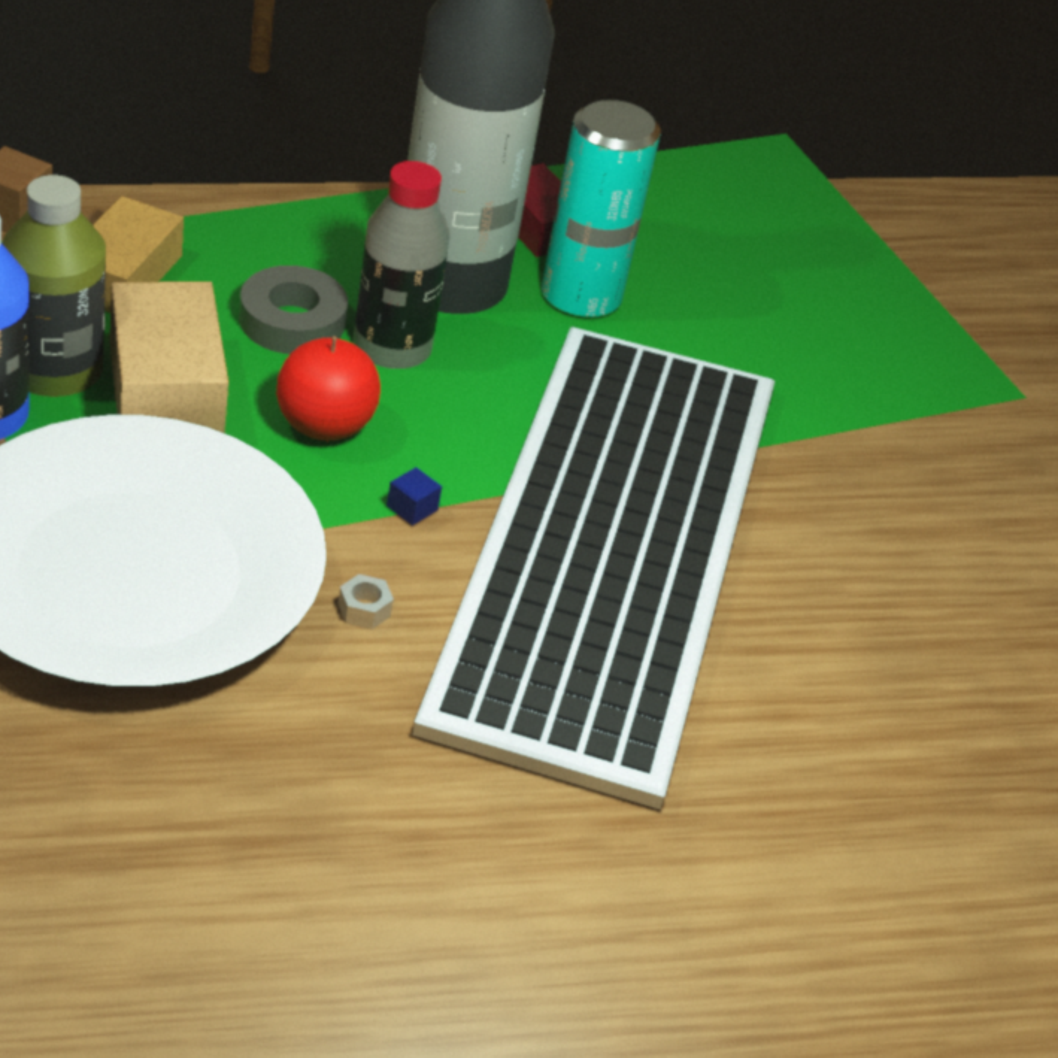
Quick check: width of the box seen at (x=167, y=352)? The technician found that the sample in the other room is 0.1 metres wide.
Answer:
Approx. 0.06 metres.
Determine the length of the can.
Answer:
Approx. 0.14 metres.
